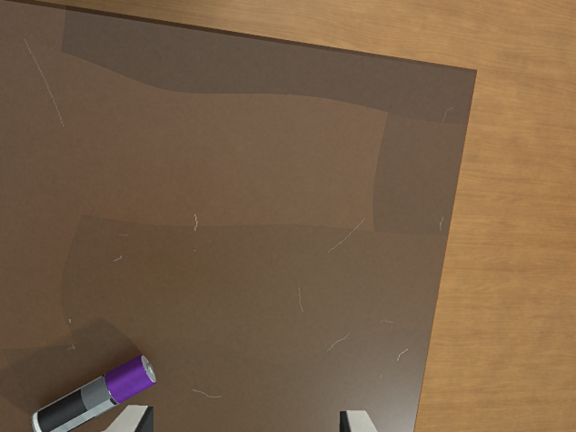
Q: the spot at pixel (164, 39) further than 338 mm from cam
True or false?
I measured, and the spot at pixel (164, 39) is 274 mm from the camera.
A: False
